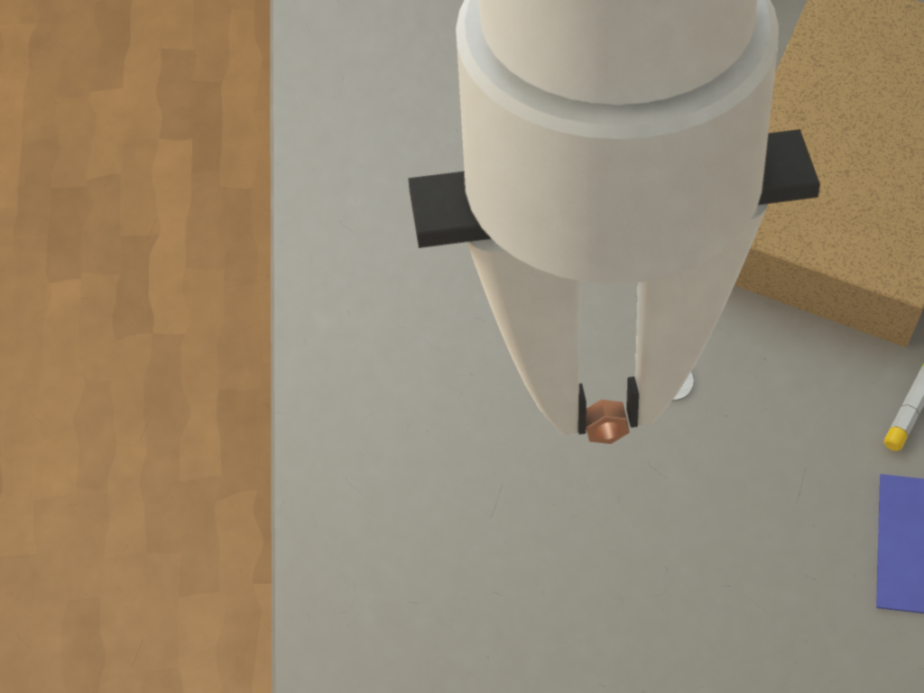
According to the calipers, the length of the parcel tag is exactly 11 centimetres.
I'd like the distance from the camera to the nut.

56.2 centimetres

